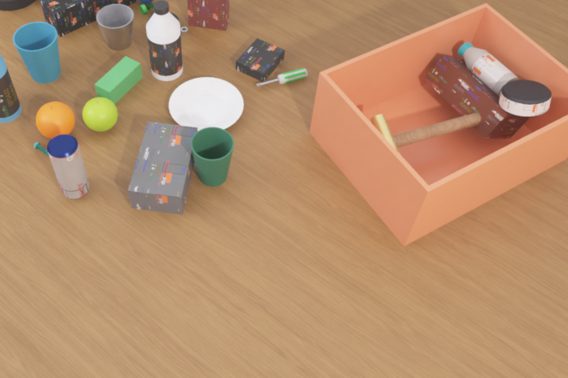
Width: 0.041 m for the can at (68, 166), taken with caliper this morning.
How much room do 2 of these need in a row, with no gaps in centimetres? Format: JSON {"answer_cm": 8.2}
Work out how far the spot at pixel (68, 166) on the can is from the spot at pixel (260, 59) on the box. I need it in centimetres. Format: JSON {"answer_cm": 40.3}
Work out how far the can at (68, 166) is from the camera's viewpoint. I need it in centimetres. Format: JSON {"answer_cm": 91.9}
